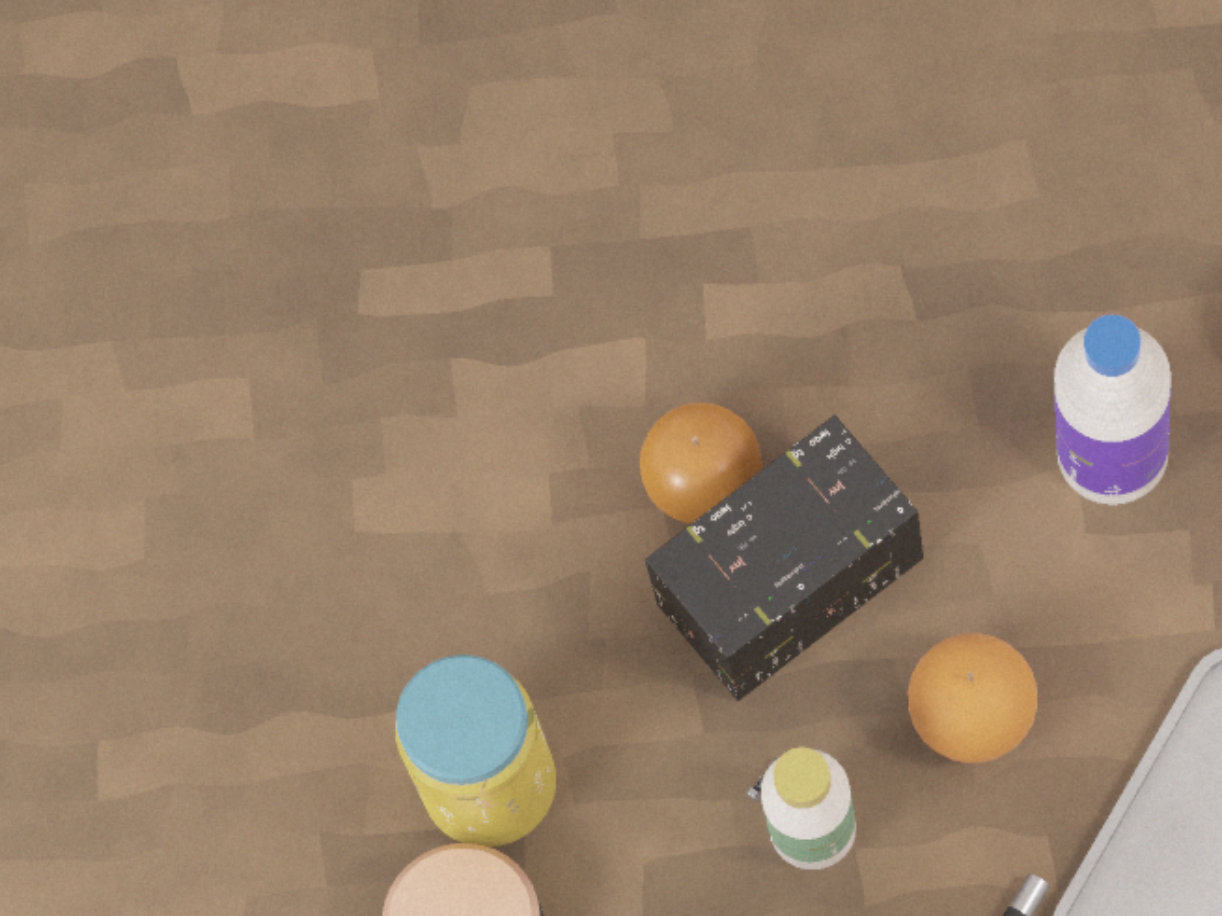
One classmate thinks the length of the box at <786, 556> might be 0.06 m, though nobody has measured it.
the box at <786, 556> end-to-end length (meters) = 0.14
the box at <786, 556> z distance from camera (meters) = 2.68
